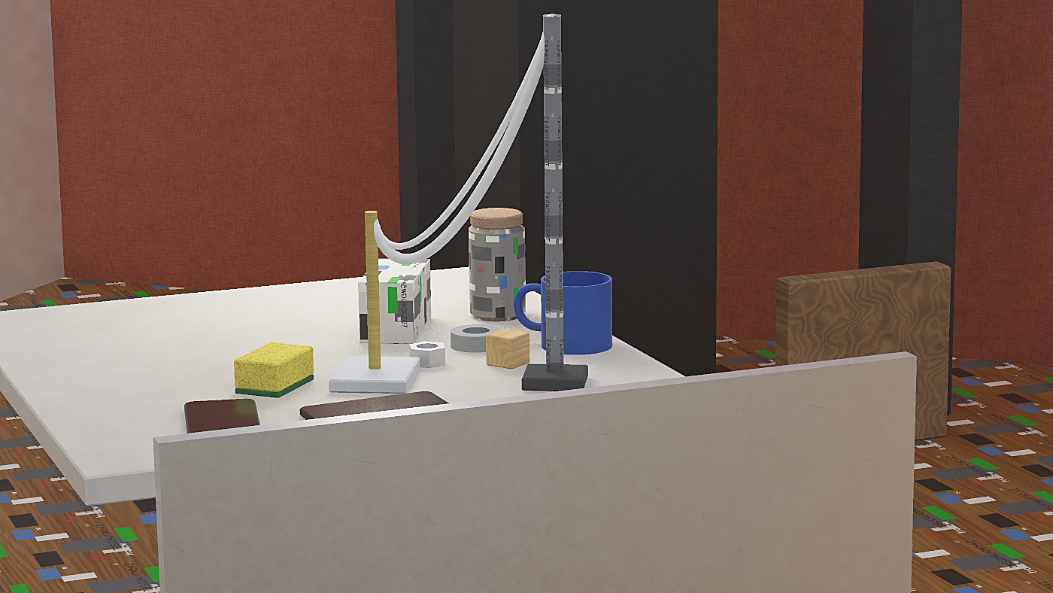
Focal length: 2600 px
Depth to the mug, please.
299 centimetres
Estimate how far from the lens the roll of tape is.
301 centimetres
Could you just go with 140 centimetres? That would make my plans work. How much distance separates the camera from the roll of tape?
301 centimetres
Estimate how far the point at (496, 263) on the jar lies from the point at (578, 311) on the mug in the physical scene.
19 centimetres
